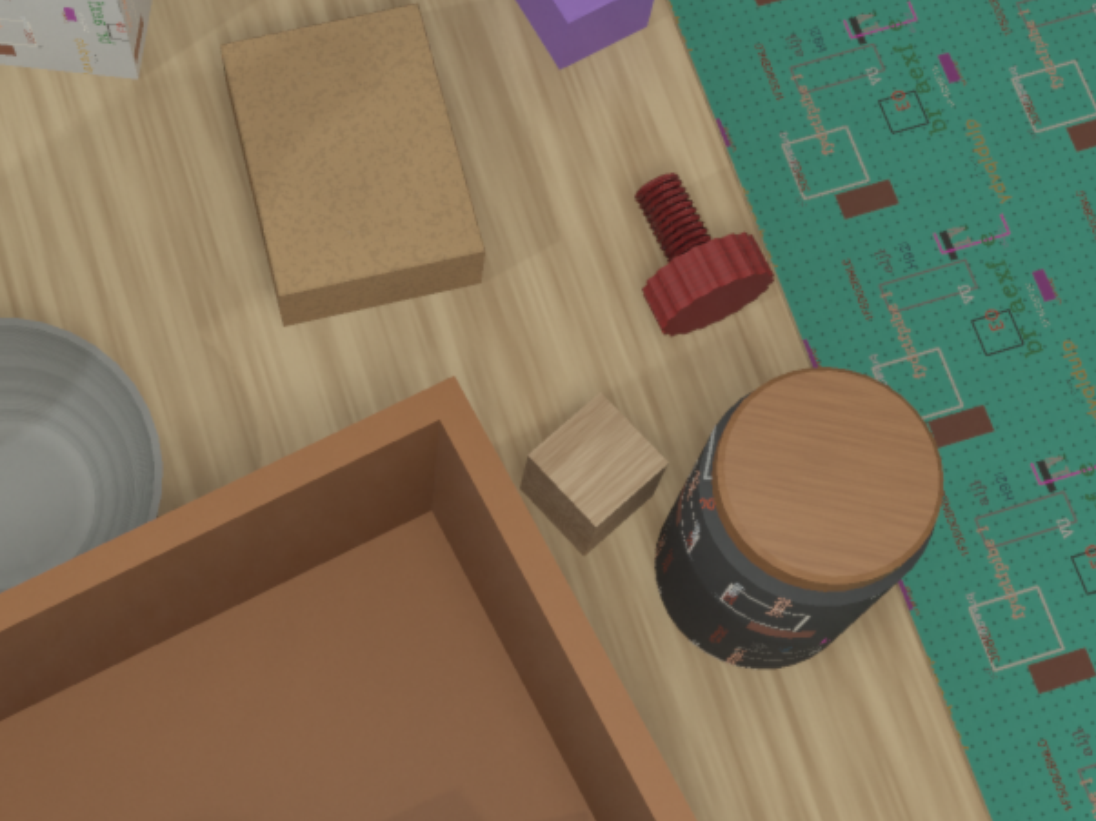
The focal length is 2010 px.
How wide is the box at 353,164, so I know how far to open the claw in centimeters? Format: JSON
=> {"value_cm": 8.1}
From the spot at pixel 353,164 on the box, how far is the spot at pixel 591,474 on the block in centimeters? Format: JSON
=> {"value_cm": 15.6}
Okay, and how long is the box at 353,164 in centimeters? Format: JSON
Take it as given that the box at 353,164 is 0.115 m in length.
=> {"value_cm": 11.5}
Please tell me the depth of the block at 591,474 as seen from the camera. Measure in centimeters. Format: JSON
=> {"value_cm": 73.8}
